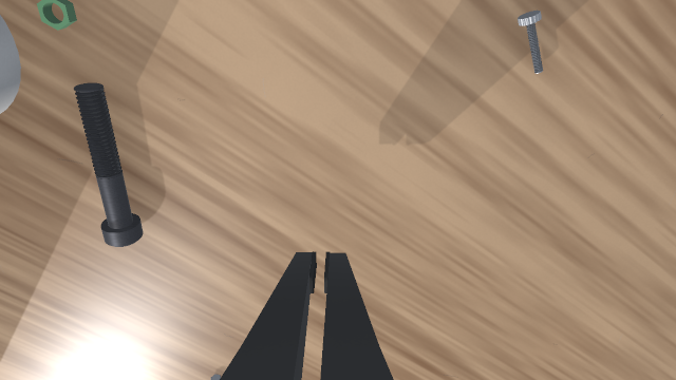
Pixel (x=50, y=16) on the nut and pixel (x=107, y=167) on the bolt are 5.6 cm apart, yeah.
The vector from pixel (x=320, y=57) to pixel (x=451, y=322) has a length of 14.8 cm.
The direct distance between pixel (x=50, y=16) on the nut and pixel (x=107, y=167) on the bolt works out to 5.6 cm.
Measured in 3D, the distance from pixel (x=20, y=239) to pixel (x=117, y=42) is 11.2 cm.
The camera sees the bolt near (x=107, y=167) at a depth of 17.1 cm.
